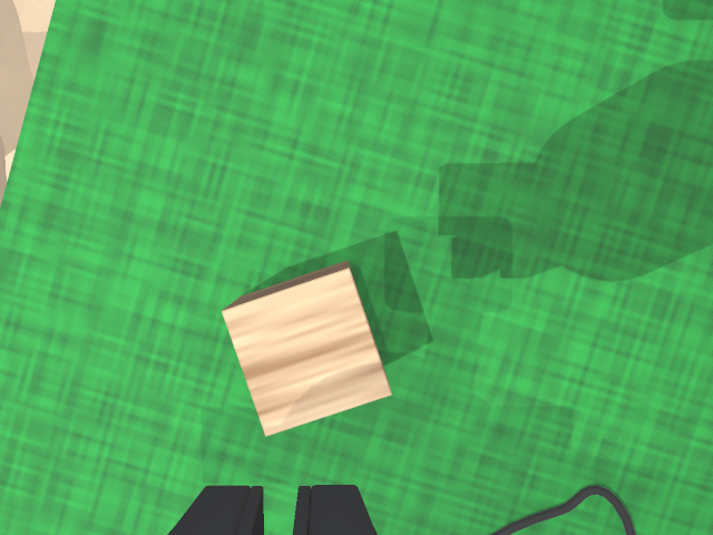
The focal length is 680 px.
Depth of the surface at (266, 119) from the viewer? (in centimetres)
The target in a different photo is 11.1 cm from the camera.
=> 28.4 cm
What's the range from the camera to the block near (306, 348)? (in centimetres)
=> 24.3 cm
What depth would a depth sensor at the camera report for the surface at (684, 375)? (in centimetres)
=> 29.7 cm
